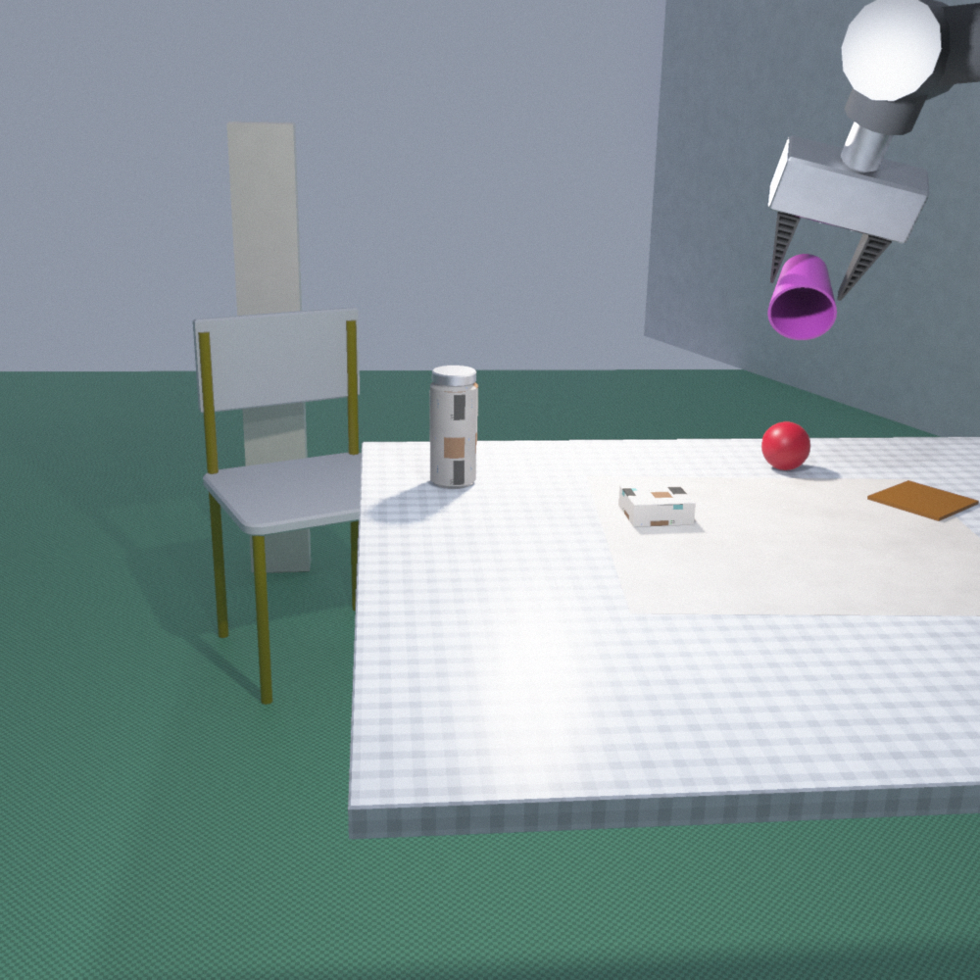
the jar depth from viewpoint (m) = 1.46
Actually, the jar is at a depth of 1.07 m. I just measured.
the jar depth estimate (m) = 1.07
